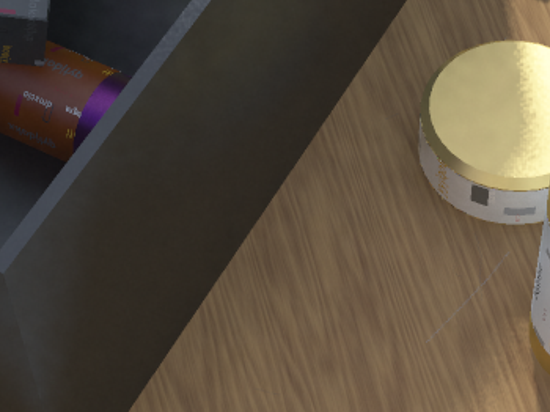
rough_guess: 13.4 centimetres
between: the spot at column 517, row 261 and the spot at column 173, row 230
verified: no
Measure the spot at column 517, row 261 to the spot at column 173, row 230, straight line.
16.5 centimetres
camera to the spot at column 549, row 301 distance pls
72.8 centimetres
